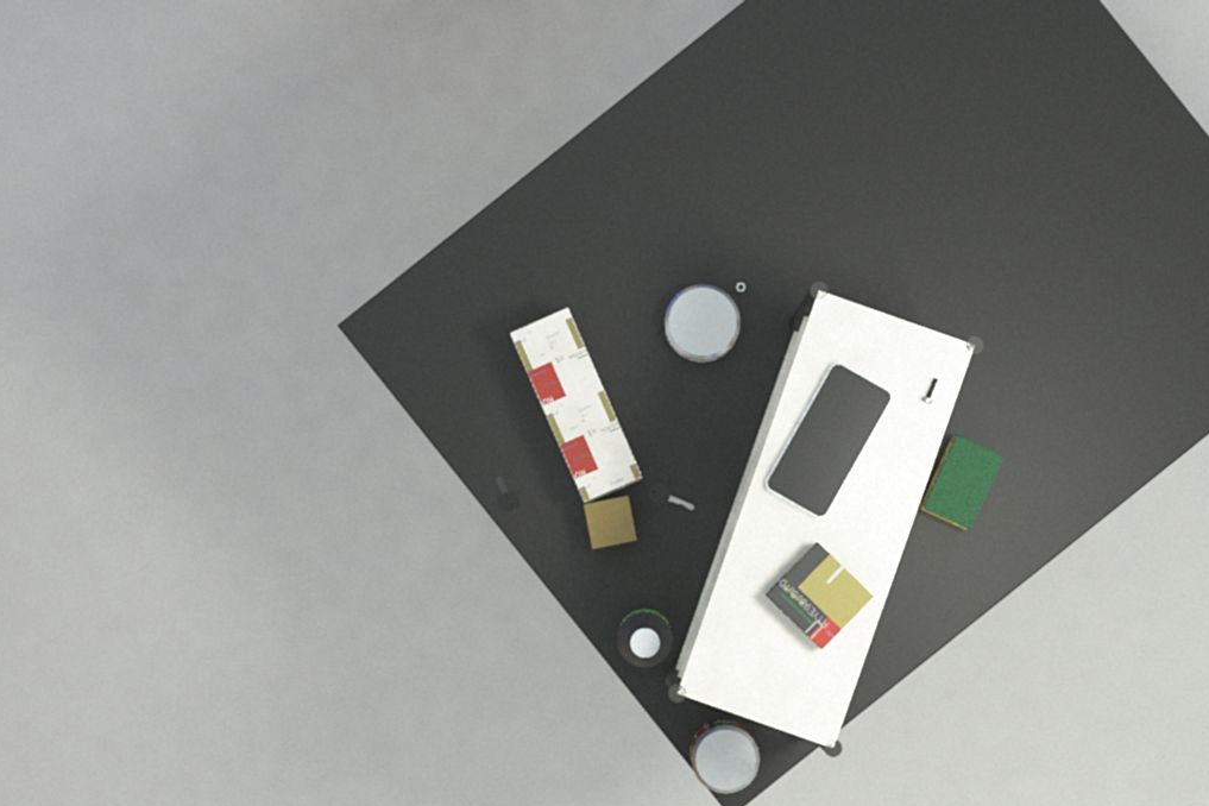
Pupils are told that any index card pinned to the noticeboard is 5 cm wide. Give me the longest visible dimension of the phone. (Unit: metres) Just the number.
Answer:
0.15
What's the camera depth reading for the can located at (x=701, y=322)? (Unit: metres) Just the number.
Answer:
2.38
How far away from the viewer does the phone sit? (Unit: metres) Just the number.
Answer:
2.1
